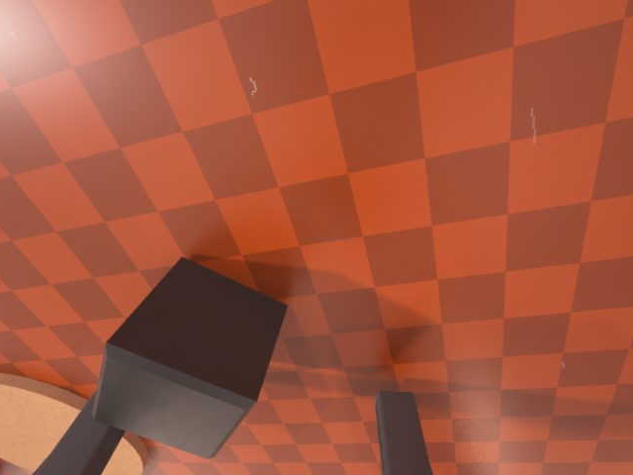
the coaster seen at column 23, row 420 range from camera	13.7 centimetres.
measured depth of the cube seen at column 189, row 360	6.1 centimetres.
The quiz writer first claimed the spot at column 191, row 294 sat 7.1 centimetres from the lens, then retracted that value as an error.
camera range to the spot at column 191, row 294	7.3 centimetres.
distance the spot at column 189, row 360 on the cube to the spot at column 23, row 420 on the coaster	13.1 centimetres.
